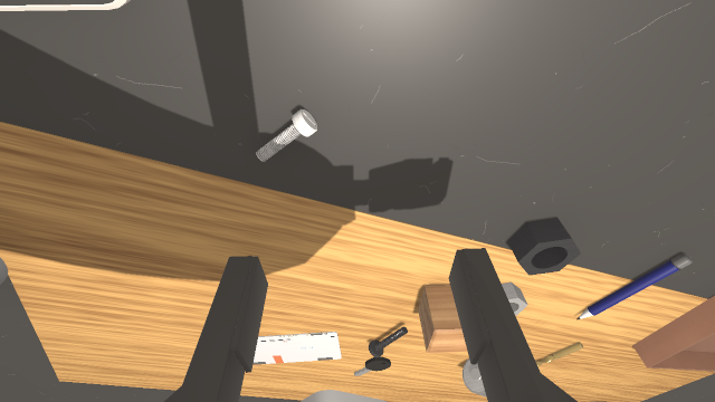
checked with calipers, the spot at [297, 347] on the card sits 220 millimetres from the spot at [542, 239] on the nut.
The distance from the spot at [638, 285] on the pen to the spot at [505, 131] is 186 millimetres.
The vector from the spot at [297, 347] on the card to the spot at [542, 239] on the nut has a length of 220 millimetres.
